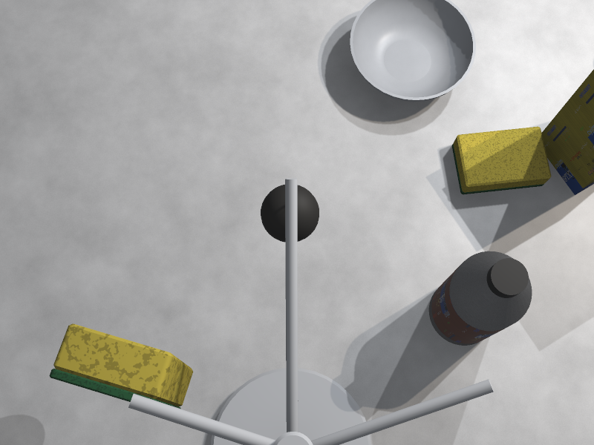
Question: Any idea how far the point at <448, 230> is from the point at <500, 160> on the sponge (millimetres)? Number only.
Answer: 90

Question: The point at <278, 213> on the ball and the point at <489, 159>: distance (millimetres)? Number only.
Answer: 358

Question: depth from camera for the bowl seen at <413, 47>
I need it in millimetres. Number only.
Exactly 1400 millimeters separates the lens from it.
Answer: 1400

